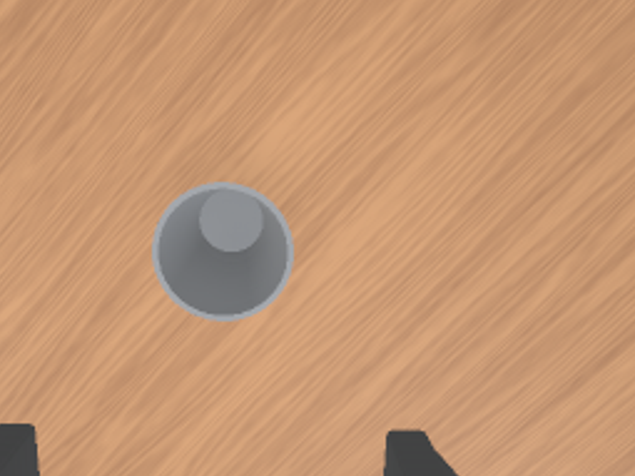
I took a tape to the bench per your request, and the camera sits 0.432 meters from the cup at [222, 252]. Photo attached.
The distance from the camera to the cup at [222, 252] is 0.432 meters.
